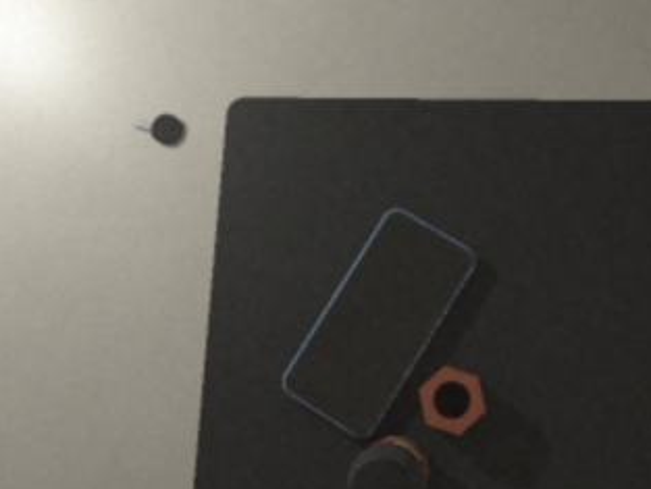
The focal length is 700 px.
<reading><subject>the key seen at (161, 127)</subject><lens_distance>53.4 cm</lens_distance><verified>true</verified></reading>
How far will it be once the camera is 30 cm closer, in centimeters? 23.4
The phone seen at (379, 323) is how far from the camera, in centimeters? 46.8
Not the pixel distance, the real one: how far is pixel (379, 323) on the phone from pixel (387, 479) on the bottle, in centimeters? 13.7
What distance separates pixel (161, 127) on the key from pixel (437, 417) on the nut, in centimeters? 29
